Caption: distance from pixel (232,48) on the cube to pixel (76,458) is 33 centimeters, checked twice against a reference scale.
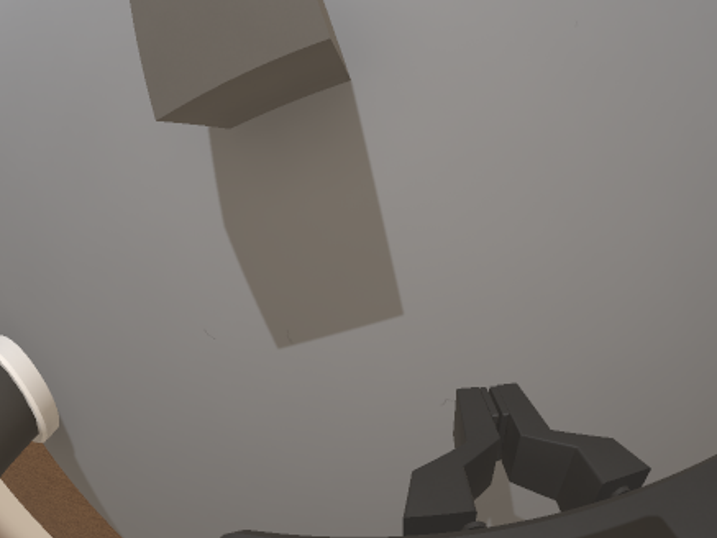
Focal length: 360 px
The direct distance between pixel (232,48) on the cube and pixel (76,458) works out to 33 centimeters.
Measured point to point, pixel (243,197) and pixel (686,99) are 20.4 centimeters apart.
